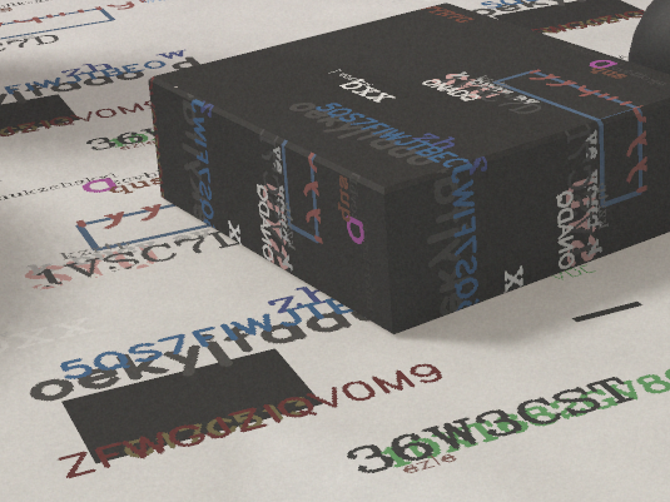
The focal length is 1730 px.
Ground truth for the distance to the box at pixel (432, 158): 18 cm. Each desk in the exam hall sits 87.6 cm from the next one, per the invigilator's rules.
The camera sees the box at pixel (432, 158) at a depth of 18 cm.
